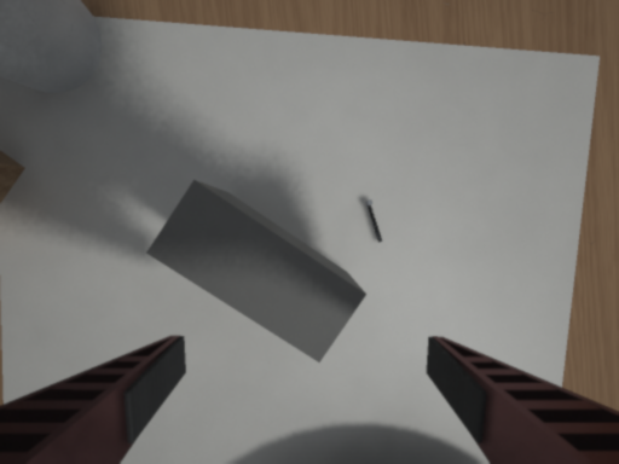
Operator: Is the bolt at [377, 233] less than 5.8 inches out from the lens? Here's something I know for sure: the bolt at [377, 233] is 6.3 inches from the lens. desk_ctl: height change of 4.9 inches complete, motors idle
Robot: No
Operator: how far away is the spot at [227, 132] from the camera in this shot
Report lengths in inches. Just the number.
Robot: 6.2
